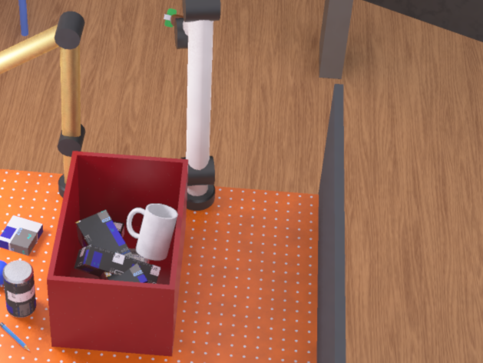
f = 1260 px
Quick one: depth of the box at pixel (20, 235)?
That's 9.5 feet.
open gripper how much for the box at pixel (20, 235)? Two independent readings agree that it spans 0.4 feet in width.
I'll go with the given 0.4 feet.
